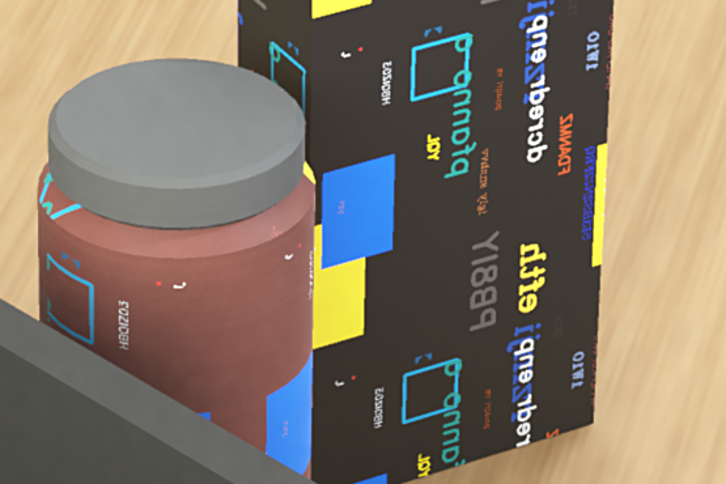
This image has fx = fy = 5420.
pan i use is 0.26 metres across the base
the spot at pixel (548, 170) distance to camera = 1.42 metres
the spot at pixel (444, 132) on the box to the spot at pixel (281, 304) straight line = 0.08 metres
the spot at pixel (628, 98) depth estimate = 1.63 metres
